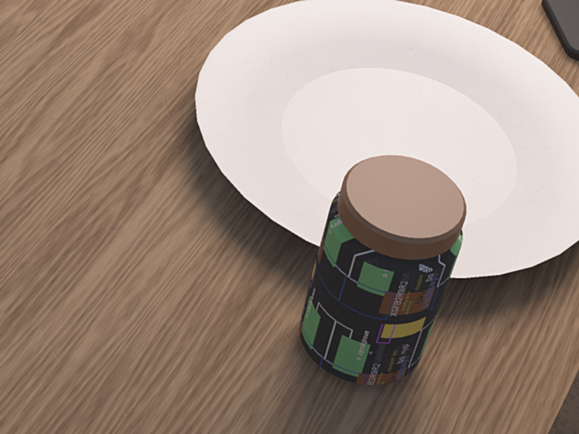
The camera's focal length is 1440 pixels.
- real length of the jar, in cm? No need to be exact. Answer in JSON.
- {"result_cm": 12}
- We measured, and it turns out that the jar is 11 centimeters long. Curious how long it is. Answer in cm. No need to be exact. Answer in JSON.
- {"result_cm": 11}
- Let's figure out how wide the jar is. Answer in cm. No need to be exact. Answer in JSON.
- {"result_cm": 6}
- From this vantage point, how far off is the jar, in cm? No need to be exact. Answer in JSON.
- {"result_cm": 63}
